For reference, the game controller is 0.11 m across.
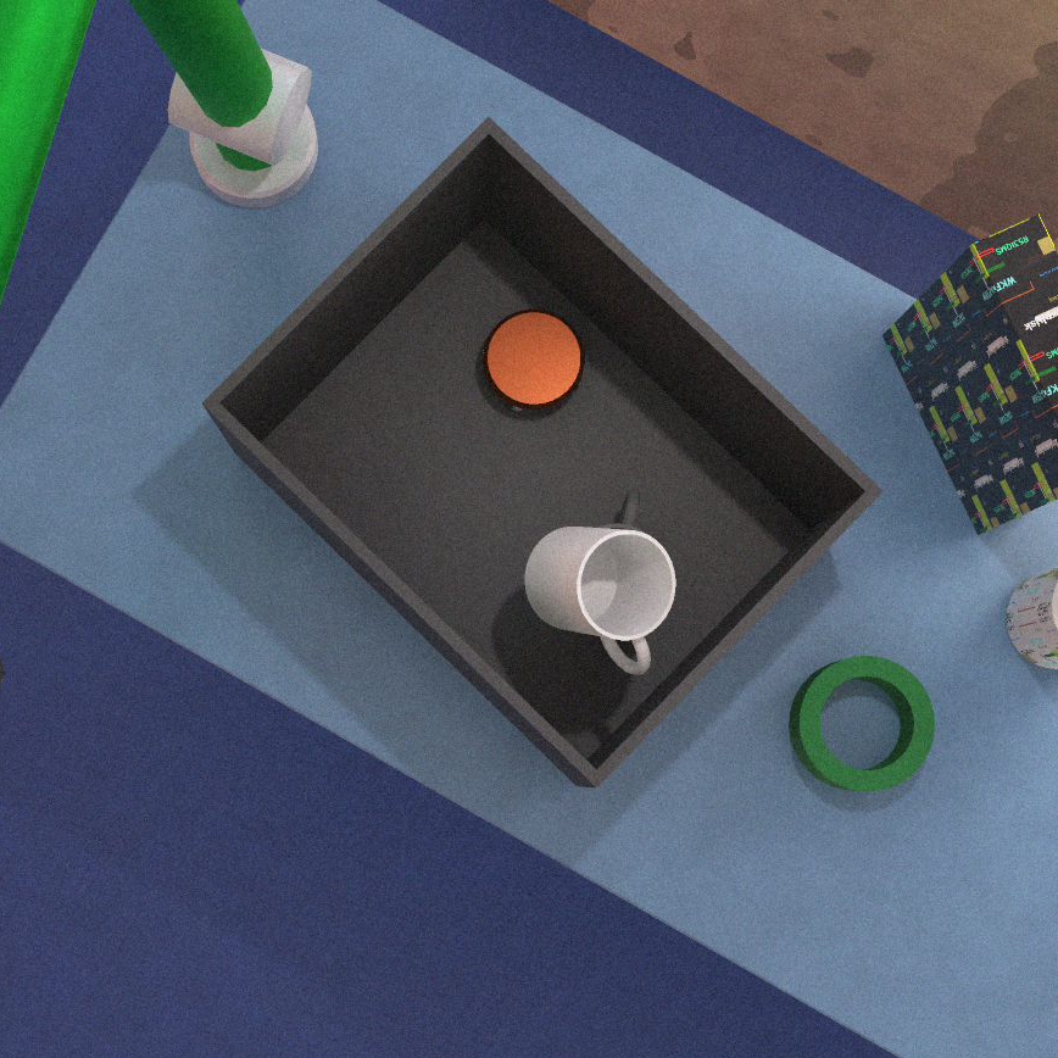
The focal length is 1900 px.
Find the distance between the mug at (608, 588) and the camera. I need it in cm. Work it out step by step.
Actual size ≈ 11.3 cm
Edge pixels: (539, 542), (663, 619)
Size in the image = √((663 - 539)² + (619 - 542)²) = 146 px
Distance = focal length × actual size / size in the image = 1900 × 11.3 / 146 = 147.1 cm
